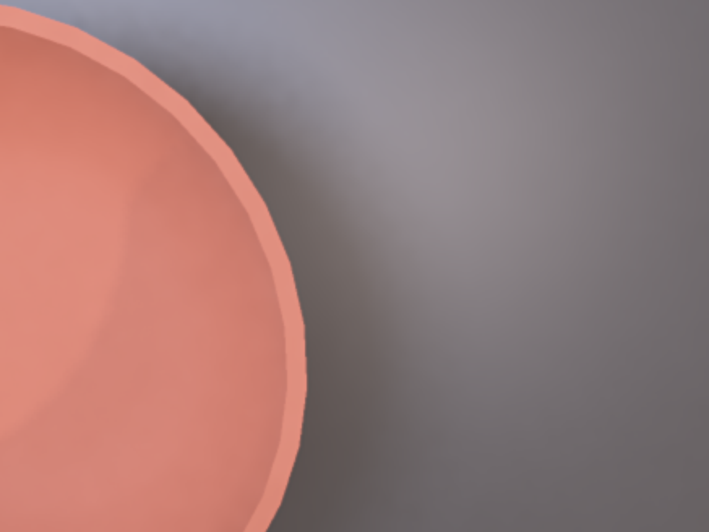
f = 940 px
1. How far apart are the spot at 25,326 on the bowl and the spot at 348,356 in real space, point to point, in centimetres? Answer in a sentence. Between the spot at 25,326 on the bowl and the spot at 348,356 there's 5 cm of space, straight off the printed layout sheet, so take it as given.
I get 5 cm.
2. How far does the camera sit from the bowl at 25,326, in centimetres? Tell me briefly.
15.4 cm.
